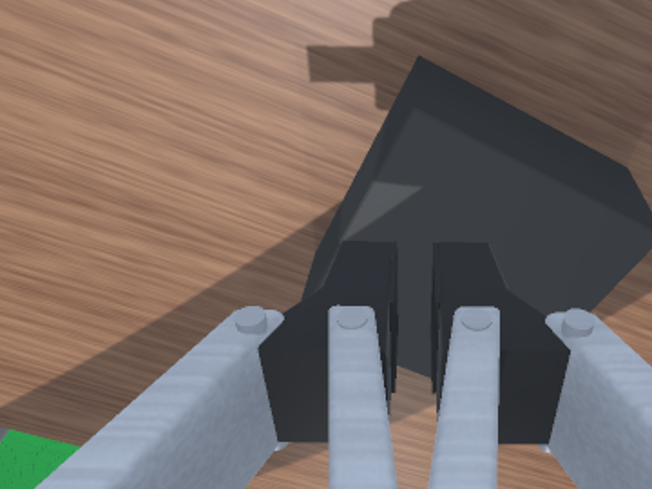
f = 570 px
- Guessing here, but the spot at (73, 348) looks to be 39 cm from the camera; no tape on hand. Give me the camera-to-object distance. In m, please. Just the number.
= 0.338
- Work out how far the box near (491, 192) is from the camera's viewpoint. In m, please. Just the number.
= 0.181
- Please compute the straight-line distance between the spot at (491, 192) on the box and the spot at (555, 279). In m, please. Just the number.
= 0.044
